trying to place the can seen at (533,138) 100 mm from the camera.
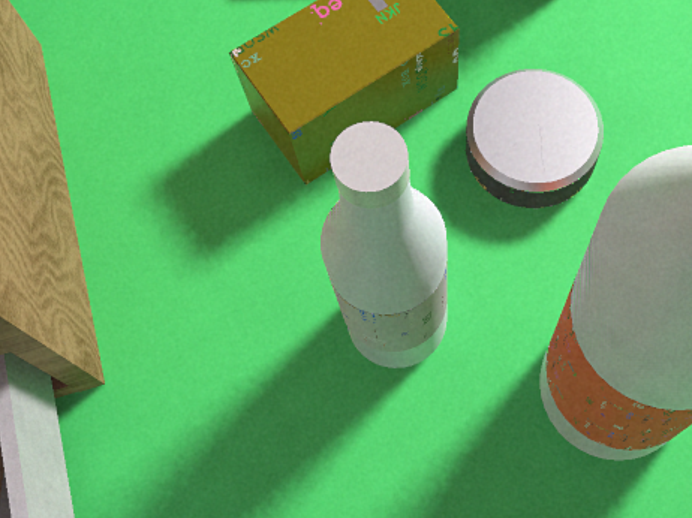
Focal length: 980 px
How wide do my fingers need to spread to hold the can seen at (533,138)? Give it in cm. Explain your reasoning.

Depth ≈ 59.7 cm
Endpoints: (466, 138), (602, 138)
Span in the image = 602 - 466 = 136 px
Physical span = depth * span in the image / focal length = 59.7 * 136 / 980 = 8.3 cm
